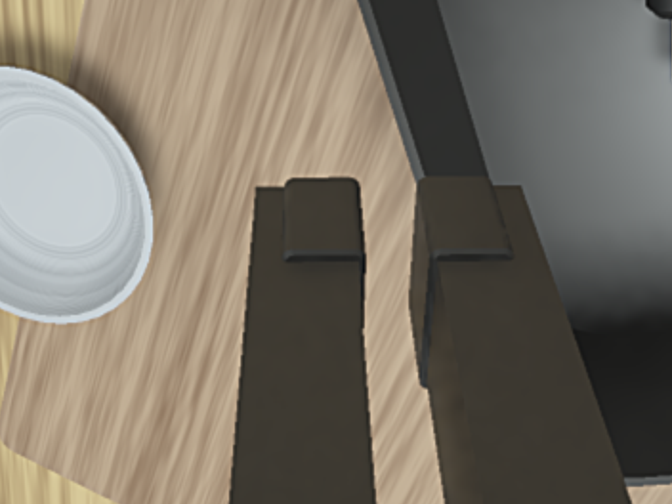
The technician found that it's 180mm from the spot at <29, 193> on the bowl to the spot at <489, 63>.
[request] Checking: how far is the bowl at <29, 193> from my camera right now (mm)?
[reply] 347
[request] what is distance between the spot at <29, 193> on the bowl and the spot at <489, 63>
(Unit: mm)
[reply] 180
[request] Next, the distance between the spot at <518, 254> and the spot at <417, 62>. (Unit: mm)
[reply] 139
